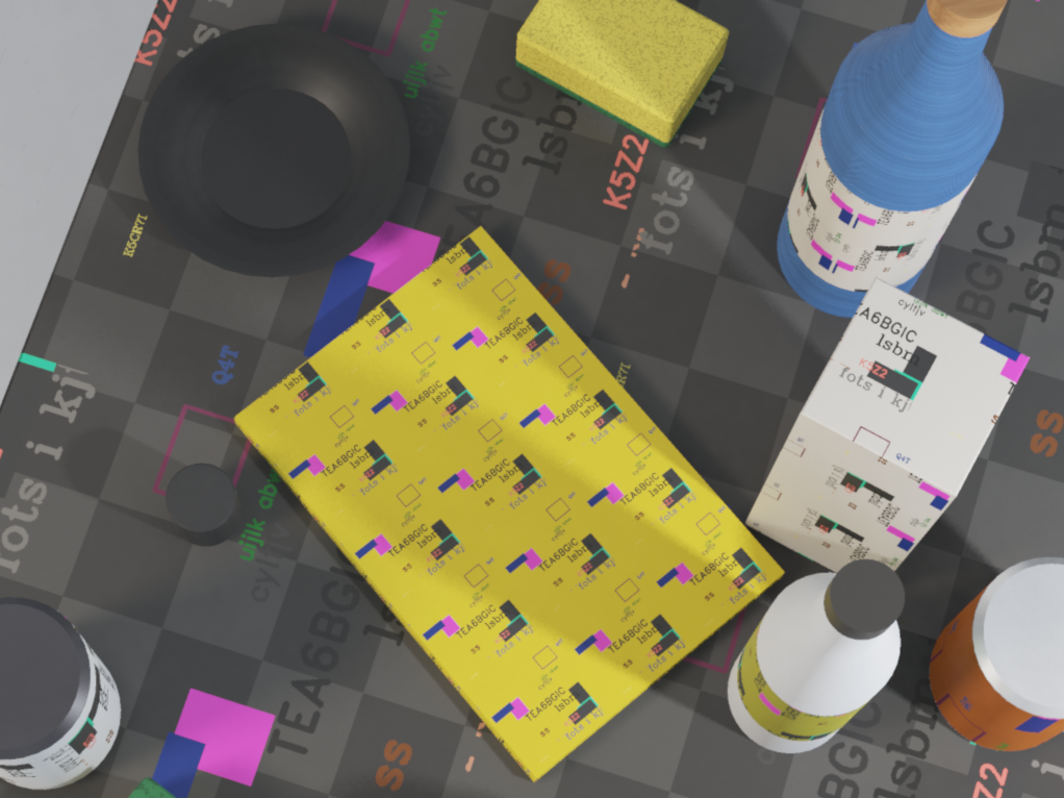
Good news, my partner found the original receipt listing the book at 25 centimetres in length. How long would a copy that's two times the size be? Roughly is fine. 50 centimetres
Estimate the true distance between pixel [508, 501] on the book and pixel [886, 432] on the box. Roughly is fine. About 26 centimetres
